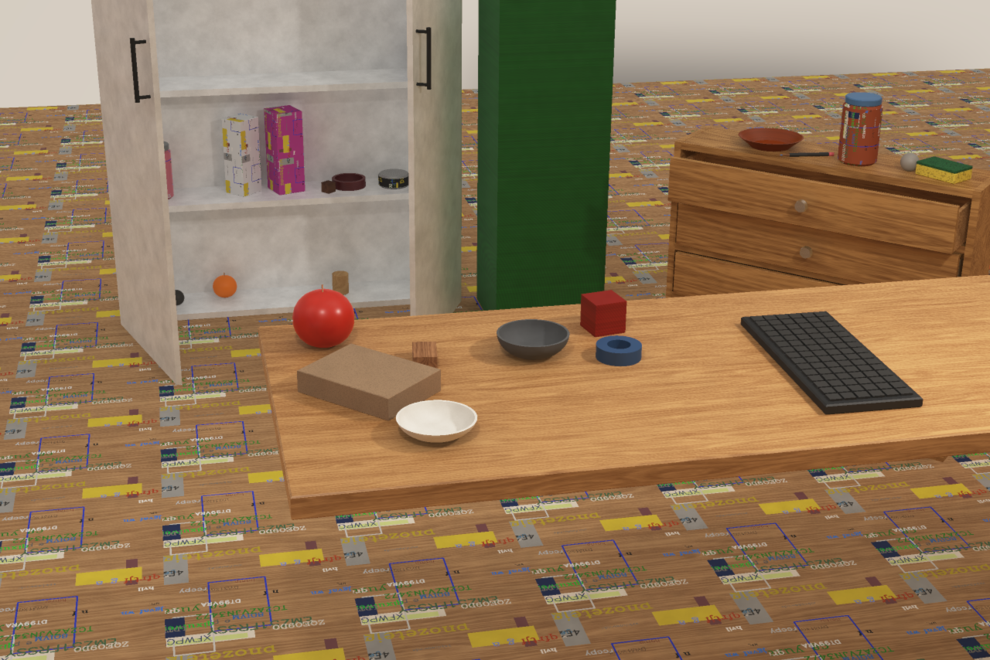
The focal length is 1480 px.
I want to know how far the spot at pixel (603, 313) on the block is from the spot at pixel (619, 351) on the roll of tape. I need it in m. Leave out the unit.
0.1
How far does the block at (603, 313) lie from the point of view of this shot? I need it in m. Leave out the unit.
2.06
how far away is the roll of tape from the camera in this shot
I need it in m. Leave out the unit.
1.97
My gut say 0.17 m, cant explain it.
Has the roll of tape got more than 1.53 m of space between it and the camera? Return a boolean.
true
